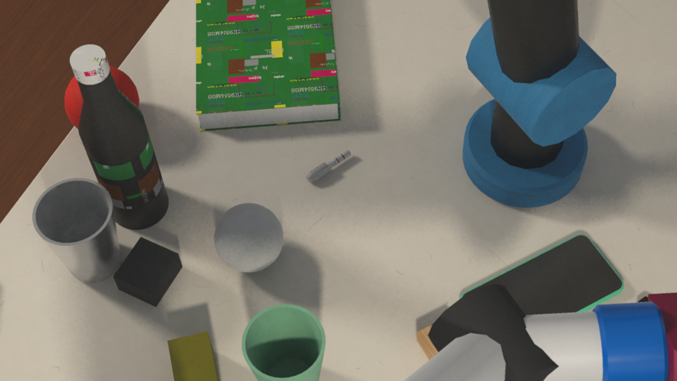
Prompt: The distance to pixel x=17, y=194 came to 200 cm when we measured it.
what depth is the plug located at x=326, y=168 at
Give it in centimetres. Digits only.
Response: 101.2

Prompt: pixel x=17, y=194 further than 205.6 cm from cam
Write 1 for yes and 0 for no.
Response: 0

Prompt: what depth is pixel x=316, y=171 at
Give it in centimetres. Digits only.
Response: 100.9

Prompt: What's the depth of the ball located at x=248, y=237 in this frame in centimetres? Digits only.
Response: 91.7

